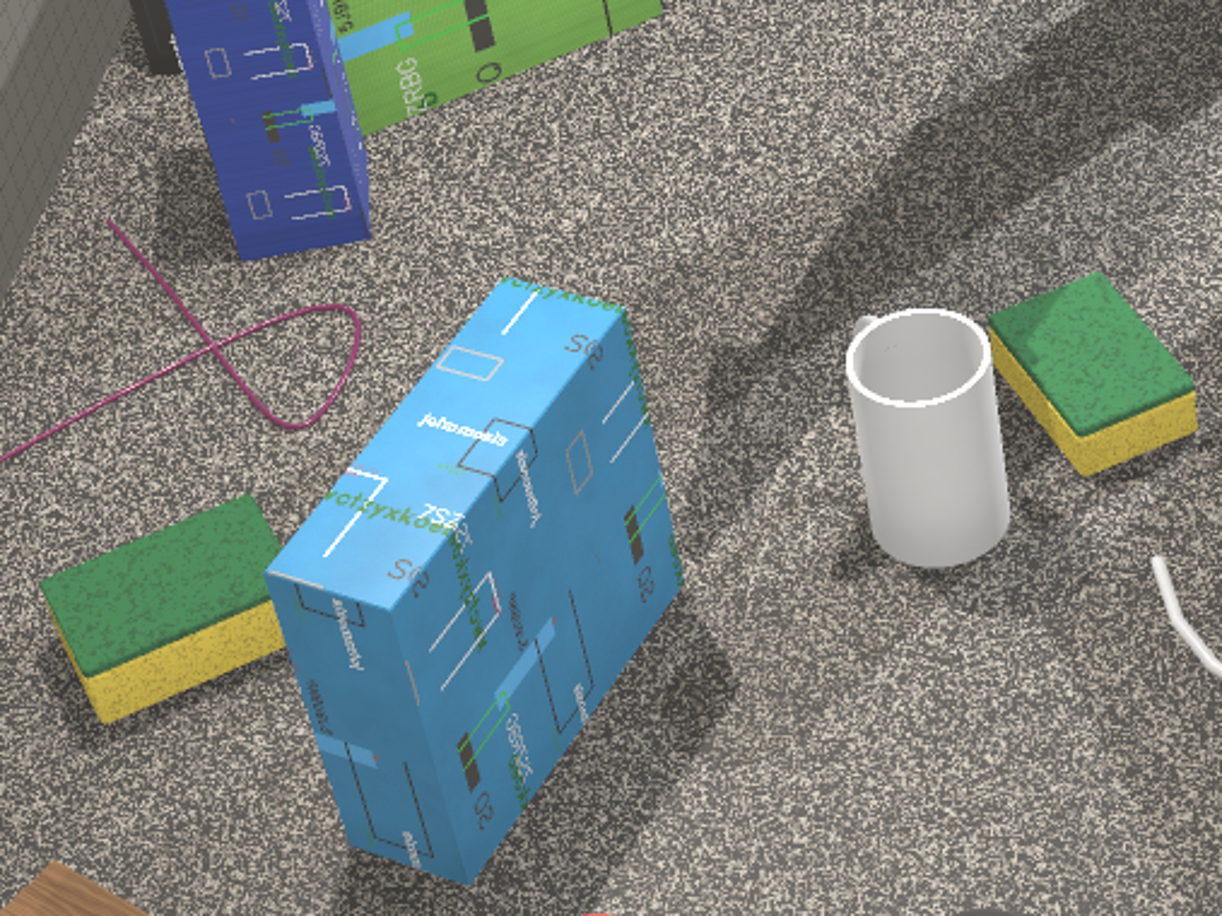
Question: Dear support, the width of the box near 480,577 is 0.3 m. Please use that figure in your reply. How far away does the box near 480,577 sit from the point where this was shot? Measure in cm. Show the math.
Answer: Real size ≈ 30.0 cm (as stated)
Edges: (330, 780), (634, 351)
Apparent size = √((634 − 330)² + (780 − 351)²) = 526 px
Focal length ≈ 3680 px
Distance = focal length × real size / apparent size = 3680 × 30.0 / 526 = 209.9 cm
